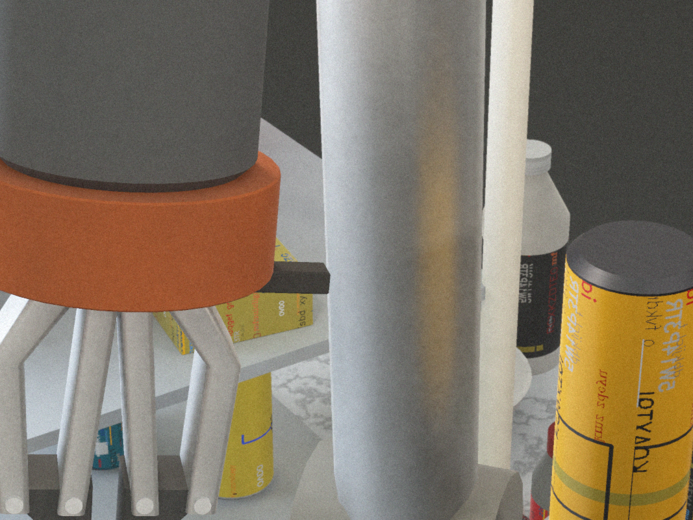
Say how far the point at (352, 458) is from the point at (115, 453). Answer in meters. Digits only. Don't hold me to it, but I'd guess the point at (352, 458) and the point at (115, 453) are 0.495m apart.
0.434

